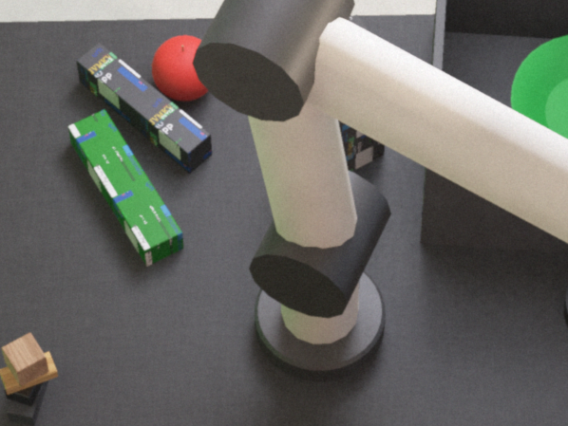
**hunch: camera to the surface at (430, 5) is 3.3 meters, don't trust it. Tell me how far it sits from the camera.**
3.8 meters.

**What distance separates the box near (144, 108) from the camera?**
2.51 meters.

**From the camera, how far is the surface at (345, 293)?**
2.21 meters.

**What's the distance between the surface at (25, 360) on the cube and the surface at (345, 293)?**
0.35 meters.

